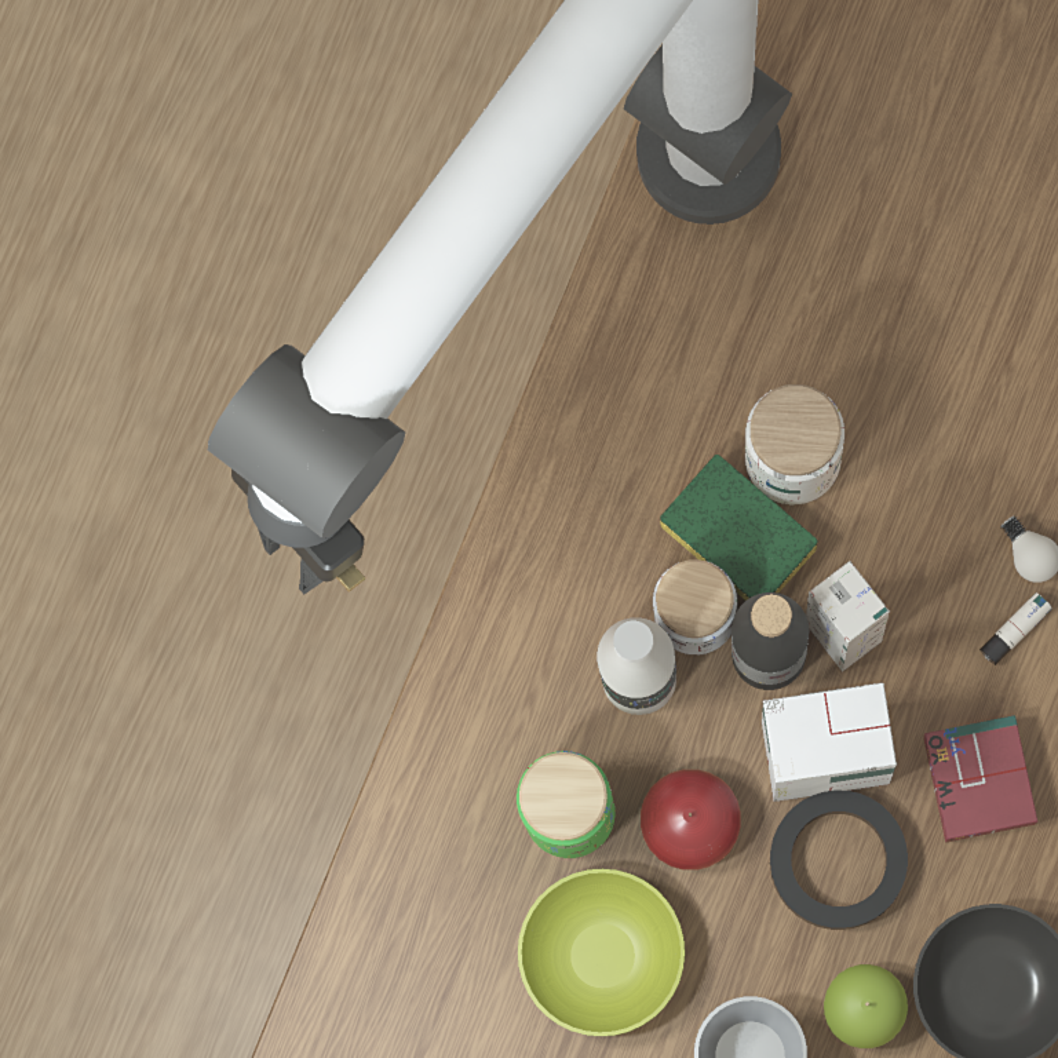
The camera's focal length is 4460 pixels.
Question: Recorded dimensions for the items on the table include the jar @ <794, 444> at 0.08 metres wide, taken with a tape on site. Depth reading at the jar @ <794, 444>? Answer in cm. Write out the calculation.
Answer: Real size = 8.0 cm, as given
Edge pixels: (745, 444), (842, 444)
Size in the image = 842 - 745 = 97 px
Distance = focal length * real size / size in the image = 4460 * 8.0 / 97 = 367.8 cm
